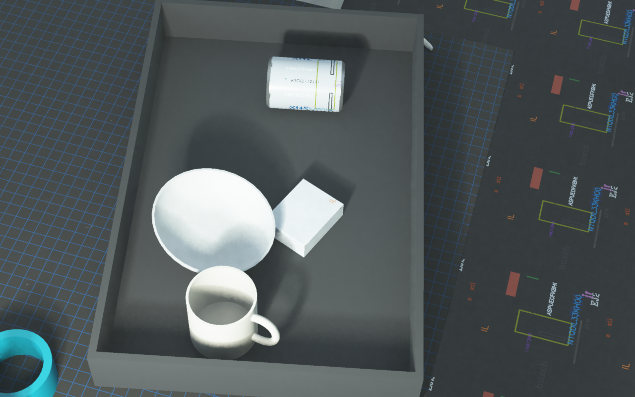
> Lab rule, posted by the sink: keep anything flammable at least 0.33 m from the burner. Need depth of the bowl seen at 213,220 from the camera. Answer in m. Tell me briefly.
Somewhere near 1.5 m.
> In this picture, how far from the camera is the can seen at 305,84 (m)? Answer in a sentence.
I'd estimate 1.61 m.
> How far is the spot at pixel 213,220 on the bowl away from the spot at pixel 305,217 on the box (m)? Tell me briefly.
Looks like 0.12 m.
